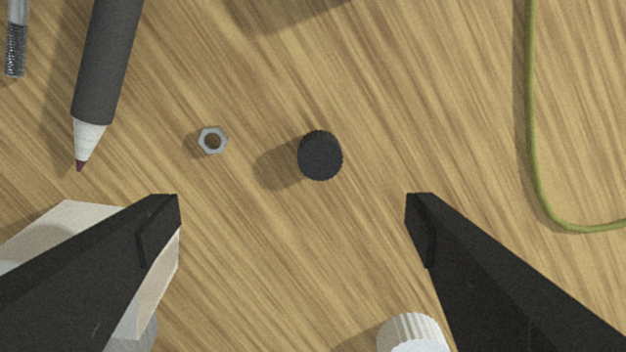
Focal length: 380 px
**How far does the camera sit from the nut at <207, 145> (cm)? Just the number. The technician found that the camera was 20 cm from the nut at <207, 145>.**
20

